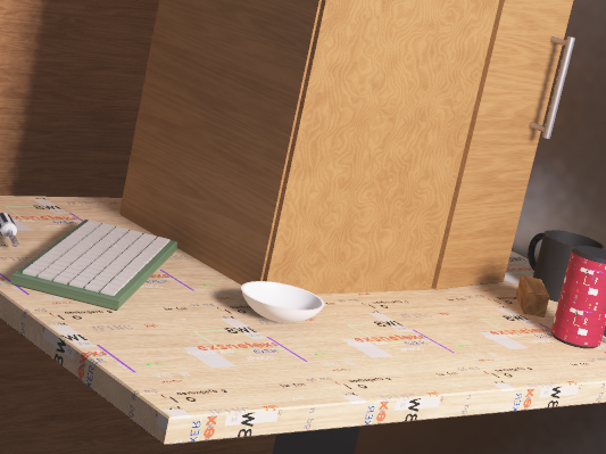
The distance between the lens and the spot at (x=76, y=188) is 2.6 m.
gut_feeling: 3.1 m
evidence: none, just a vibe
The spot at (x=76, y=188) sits 2.6 m from the camera.
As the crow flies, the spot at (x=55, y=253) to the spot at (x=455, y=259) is 0.6 m.
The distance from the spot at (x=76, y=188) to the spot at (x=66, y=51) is 0.2 m.
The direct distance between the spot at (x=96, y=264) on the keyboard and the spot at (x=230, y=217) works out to 0.2 m.
